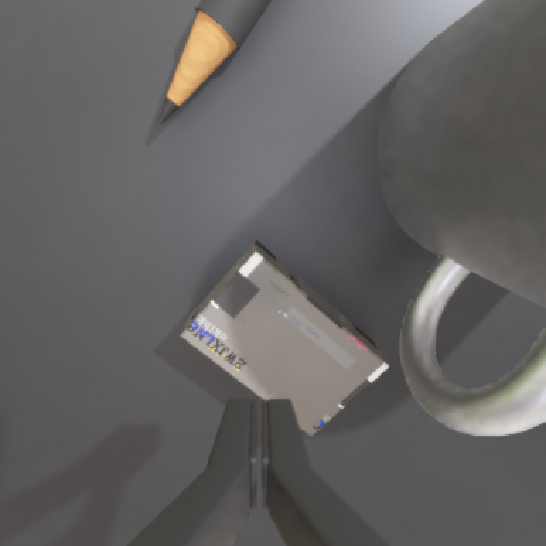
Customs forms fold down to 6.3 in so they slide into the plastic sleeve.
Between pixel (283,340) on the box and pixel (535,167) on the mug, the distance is 3.3 in.
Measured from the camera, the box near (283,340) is 4.8 in away.
